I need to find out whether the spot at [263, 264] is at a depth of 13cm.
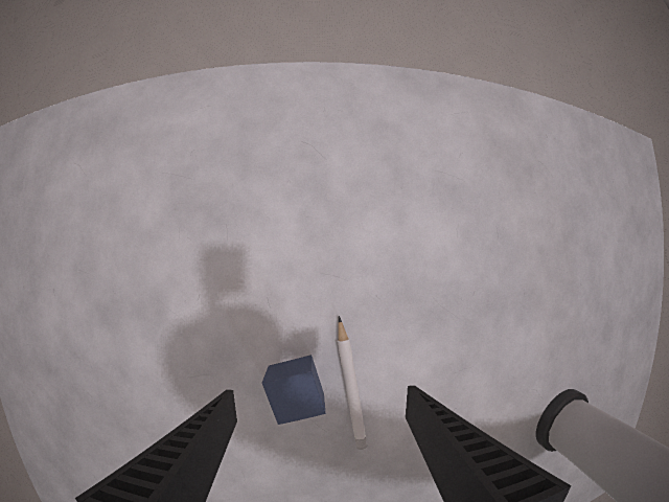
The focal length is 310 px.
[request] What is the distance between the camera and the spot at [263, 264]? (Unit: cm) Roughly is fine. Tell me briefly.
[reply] Estimated at 28cm.
